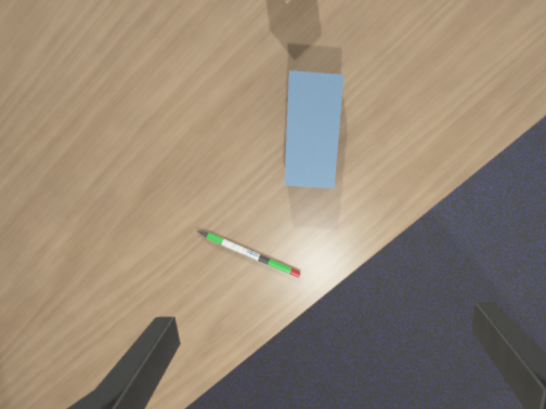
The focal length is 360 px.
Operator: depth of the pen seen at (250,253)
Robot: 17.9 in or so.
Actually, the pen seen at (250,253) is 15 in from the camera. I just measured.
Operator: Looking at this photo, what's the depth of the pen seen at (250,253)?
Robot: The camera is 15 in from the pen seen at (250,253).
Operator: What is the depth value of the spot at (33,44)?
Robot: Depth: 14 in.
